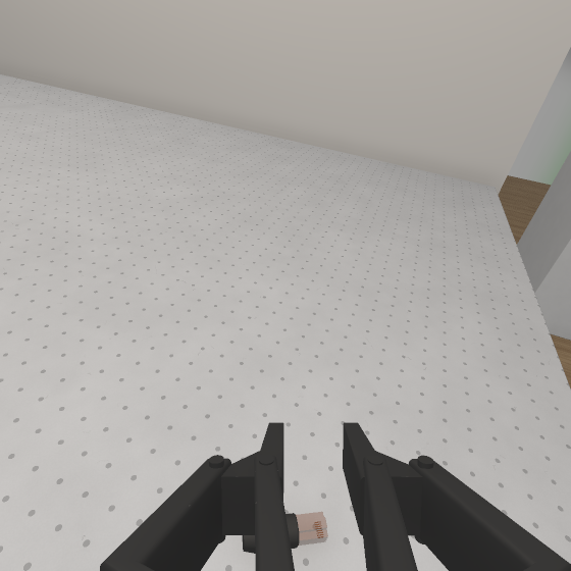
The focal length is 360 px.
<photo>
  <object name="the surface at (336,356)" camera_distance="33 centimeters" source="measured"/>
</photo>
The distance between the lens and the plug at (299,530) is 20 centimeters.
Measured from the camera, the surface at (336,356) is 33 centimeters away.
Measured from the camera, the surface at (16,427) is 24 centimeters away.
